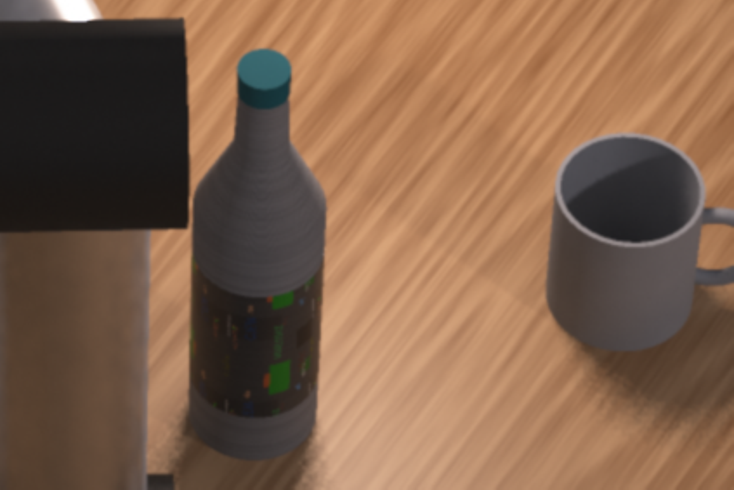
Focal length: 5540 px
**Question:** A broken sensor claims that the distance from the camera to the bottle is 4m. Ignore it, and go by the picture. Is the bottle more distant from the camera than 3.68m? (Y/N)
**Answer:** N.

